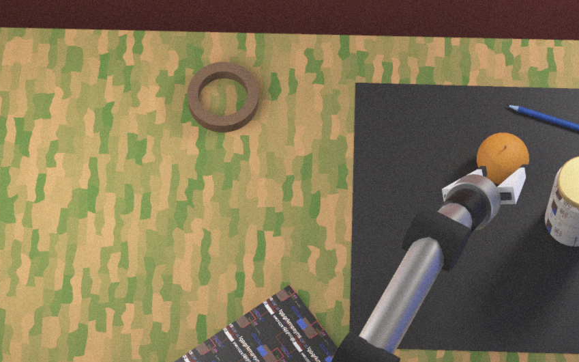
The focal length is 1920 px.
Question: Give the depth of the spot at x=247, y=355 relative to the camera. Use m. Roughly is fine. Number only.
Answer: 2.8

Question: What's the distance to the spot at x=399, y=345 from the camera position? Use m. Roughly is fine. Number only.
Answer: 2.8

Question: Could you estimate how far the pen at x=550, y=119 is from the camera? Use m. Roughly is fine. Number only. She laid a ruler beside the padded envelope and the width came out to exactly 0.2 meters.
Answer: 2.9

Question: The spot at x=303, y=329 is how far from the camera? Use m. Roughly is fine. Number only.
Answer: 2.8

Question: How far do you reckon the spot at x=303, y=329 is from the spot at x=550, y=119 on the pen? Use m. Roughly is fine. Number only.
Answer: 0.5

